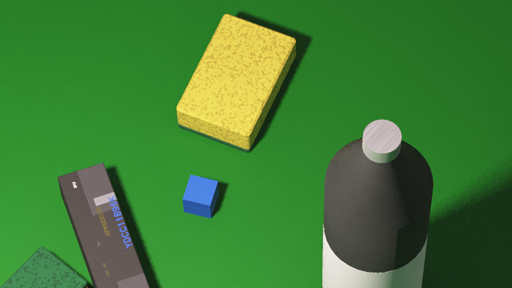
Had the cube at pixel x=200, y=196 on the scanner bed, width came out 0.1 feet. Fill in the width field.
Based on your figure, 0.1 feet.
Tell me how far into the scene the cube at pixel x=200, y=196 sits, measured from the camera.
Depth: 6.8 feet.
